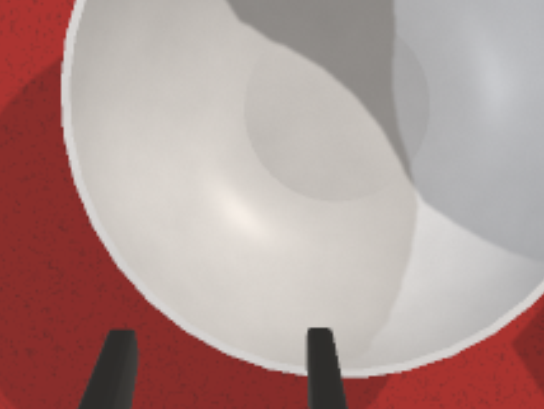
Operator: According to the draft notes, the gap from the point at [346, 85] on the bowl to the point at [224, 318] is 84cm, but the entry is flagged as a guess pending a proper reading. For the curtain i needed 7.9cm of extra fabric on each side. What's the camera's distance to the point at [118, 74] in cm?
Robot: 28.5 cm
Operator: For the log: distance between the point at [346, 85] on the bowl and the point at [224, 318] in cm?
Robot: 10.4 cm
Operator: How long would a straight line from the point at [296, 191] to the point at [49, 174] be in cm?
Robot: 10.3 cm
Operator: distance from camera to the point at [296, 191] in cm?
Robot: 31.9 cm
